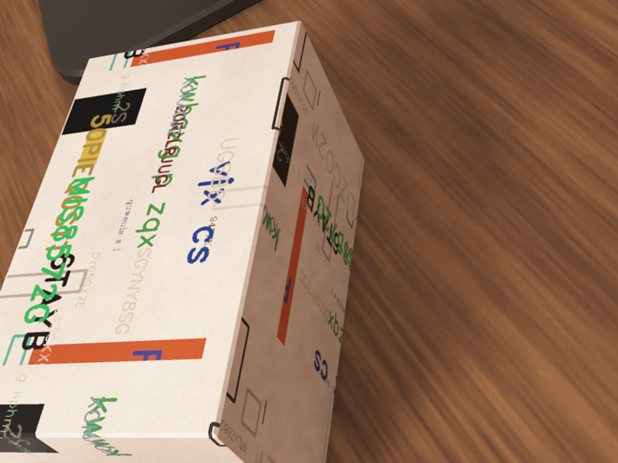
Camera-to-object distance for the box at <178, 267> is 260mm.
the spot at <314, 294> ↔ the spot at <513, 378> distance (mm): 72
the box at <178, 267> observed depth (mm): 260
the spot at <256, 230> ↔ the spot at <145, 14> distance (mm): 250
